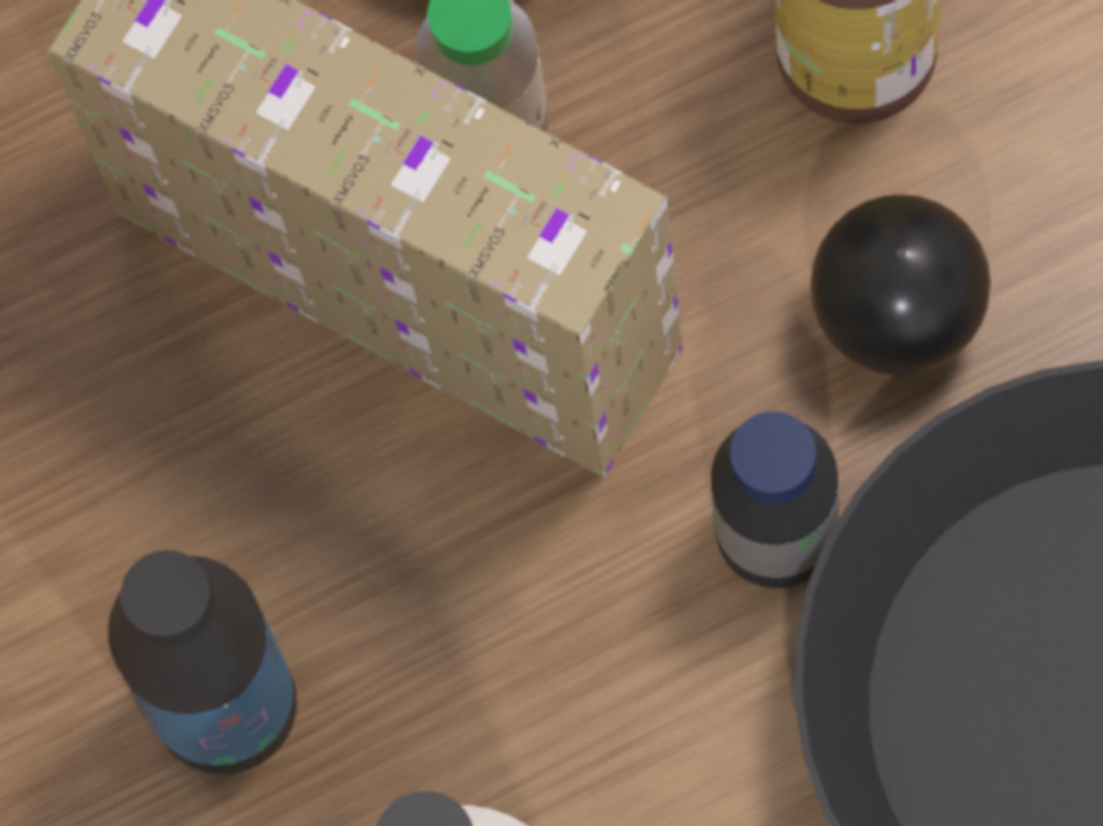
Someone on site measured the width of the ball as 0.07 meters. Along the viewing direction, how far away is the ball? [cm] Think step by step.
Physical span = 7.0 cm (as stated)
Edges: (837, 348), (964, 220)
Apparent span = sqrt((964 - 837)^2 + (348 - 220)^2) = 180 px
Focal length: about 4370 px
Depth = focal length * physical span / apparent span = 4370 * 7.0 / 180 = 169.9 cm
